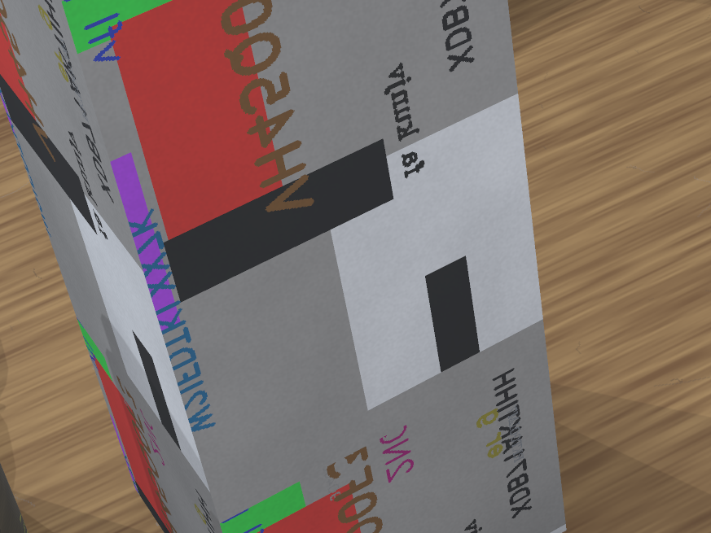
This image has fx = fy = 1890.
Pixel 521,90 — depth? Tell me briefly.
The camera is separated from pixel 521,90 by 52.6 cm.
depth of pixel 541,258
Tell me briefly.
Pixel 541,258 has a depth from the camera of 47.5 cm.
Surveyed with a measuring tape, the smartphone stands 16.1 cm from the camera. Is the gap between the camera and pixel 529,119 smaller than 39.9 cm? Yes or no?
no
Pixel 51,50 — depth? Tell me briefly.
Relative to the camera, pixel 51,50 sits at a depth of 29.5 cm.
